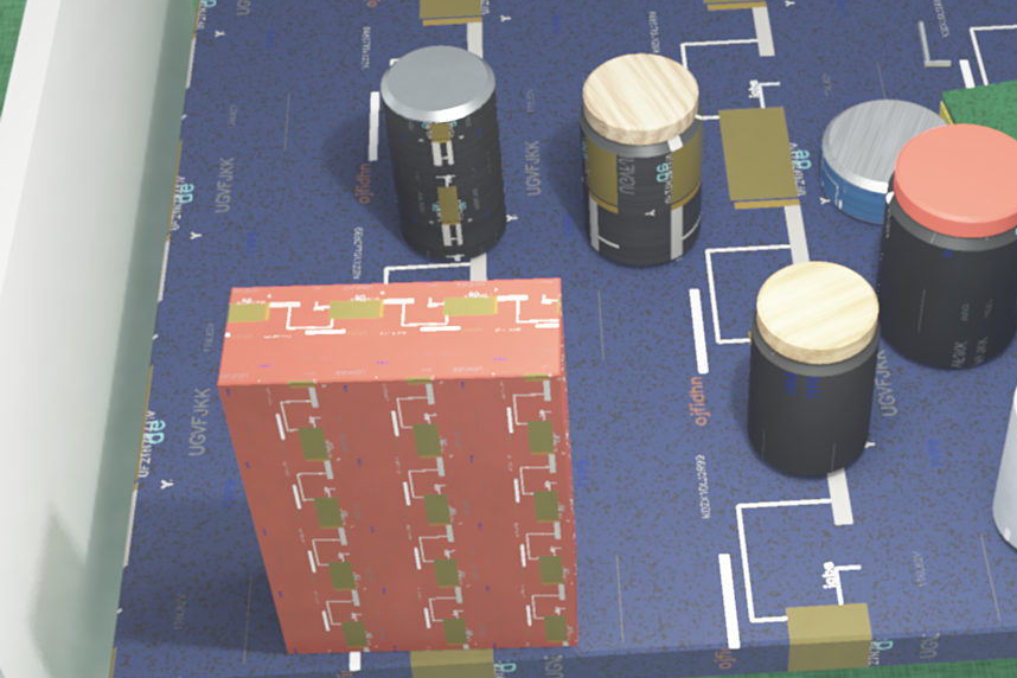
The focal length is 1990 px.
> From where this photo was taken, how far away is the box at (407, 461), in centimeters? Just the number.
91.7
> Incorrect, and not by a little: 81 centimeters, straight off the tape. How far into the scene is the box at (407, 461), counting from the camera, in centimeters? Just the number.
81
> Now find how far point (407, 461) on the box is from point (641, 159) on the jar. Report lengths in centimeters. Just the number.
26.5
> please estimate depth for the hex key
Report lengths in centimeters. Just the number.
118
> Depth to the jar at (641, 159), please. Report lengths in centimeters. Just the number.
100.8
